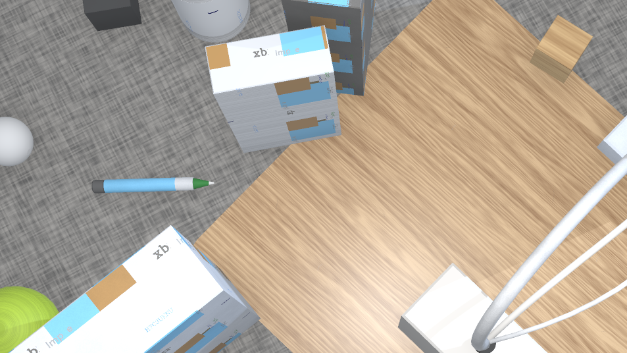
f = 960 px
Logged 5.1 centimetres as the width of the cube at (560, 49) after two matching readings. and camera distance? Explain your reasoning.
Physical size = 5.1 cm (from the question)
Edges: (543, 38), (578, 60)
Apparent size = √((578 - 543)² + (60 - 38)²) = 41 px
Depth = focal length · physical size / apparent size = 960 · 5.1 / 41 = 119.4 cm
